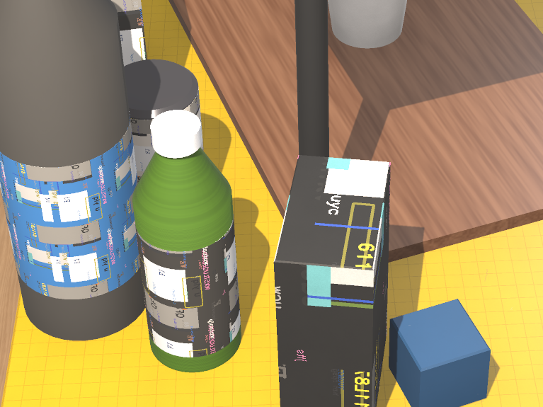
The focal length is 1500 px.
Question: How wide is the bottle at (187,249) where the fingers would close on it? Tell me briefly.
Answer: 60 mm or so.

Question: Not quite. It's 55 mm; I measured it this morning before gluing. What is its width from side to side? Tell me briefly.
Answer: 55 mm, going by the figure you gave.

